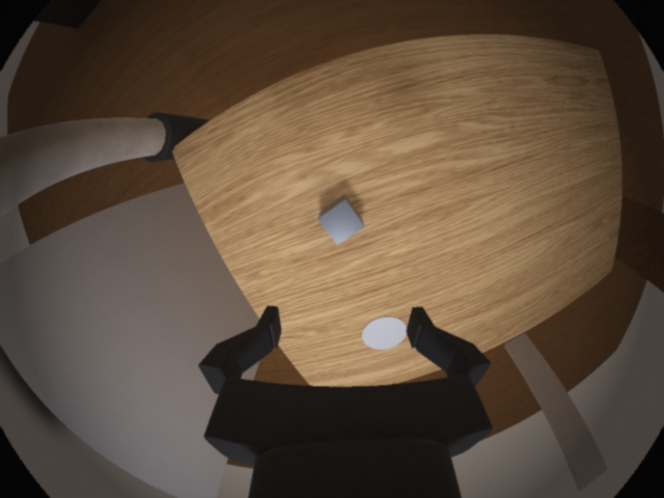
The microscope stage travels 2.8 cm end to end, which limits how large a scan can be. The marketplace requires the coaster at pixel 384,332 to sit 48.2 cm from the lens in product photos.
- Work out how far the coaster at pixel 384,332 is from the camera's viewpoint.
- About 44 cm.
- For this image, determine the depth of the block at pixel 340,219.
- About 31.1 cm.
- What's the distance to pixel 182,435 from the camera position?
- About 35.1 cm.
